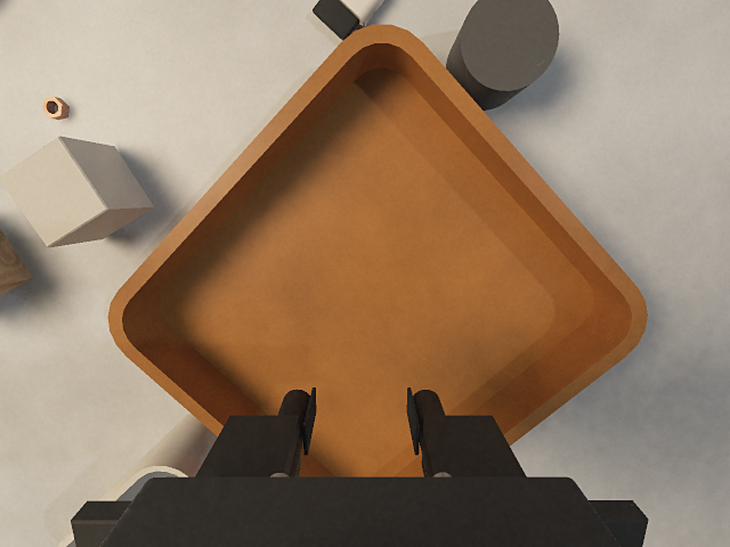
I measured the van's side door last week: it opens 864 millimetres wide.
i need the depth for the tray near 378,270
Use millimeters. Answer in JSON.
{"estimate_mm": 207}
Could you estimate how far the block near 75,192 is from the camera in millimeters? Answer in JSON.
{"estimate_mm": 171}
